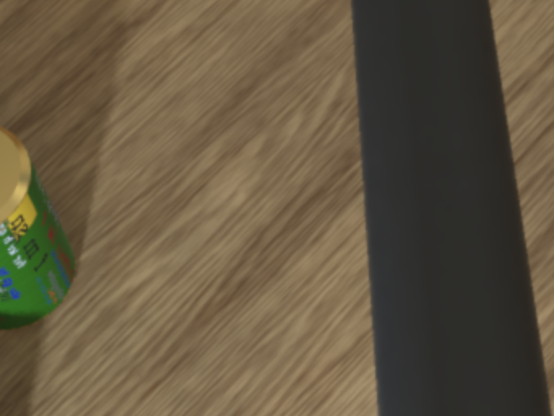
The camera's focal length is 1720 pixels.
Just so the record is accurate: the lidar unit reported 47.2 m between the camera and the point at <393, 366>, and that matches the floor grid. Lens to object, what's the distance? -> It looks closer to 47.2 cm, so I'd double-check that 47.2 m.
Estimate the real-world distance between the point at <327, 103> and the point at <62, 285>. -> 19.6 cm.
